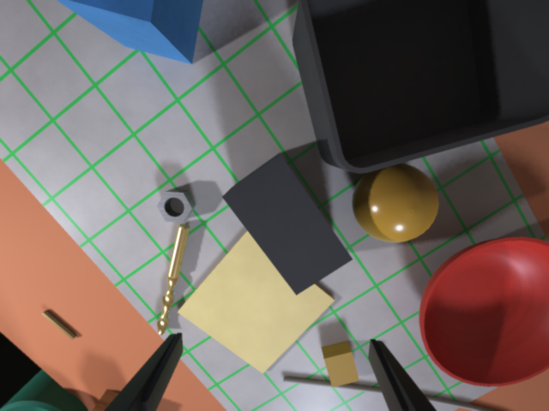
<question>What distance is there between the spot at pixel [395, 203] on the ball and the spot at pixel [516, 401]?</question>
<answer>28.6 cm</answer>
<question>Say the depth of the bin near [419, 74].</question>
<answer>22.3 cm</answer>
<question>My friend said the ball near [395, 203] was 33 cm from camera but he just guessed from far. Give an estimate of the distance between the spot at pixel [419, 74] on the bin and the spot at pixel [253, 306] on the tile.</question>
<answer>24.4 cm</answer>
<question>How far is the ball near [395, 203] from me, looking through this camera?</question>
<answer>18.8 cm</answer>
